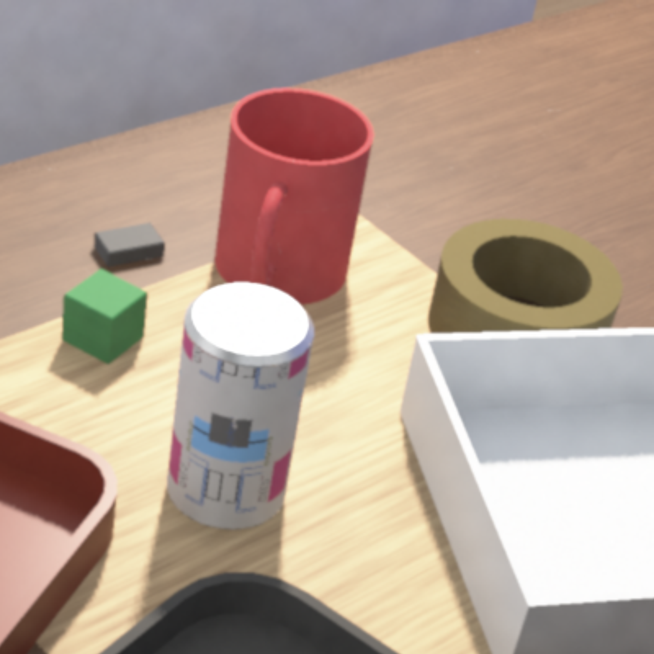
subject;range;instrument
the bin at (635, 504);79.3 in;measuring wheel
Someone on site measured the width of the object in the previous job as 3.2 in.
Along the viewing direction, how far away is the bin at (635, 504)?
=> 79.3 in
